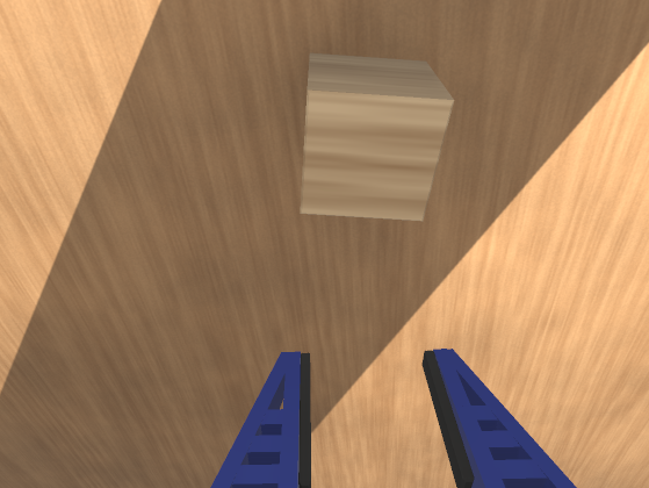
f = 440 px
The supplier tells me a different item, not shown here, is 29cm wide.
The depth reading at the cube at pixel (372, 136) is 10cm.
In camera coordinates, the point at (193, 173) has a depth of 15cm.
